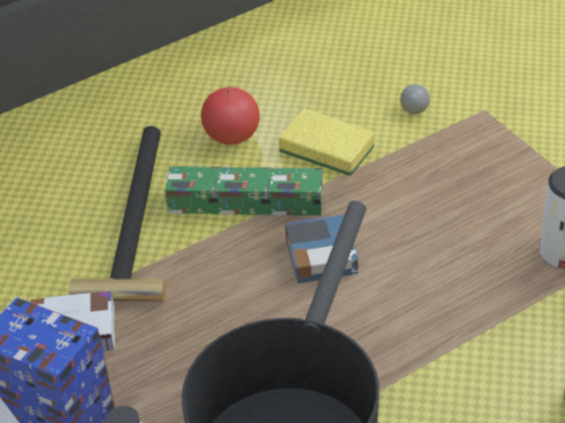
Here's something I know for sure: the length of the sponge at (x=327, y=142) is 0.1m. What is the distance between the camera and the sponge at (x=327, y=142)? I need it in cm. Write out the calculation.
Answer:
Actual size ~ 10.0 cm (given)
Edge pixels: (285, 128), (367, 155)
Size in the image = sqrt((367 - 285)**2 + (155 - 128)**2) = 86 px
Focal length ~ 1280 px
Depth = focal length * actual size / size in the image = 1280 * 10.0 / 86 = 148.8 cm
